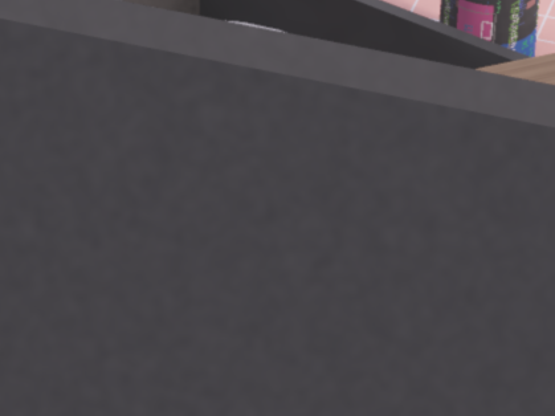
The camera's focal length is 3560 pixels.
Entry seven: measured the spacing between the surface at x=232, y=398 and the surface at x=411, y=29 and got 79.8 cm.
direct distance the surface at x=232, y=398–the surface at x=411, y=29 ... 79.8 cm.
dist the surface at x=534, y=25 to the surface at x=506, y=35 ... 2.1 cm.
